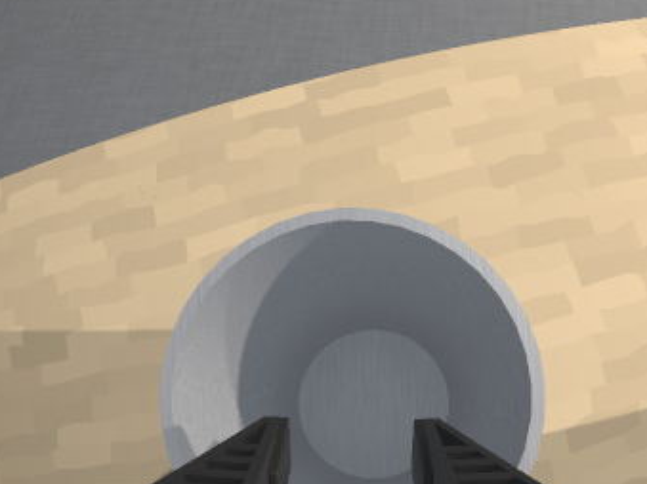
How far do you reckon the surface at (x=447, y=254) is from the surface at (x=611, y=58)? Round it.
17 centimetres.
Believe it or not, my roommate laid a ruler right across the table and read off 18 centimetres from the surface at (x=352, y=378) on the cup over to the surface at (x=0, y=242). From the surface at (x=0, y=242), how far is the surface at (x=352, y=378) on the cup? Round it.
18 centimetres.
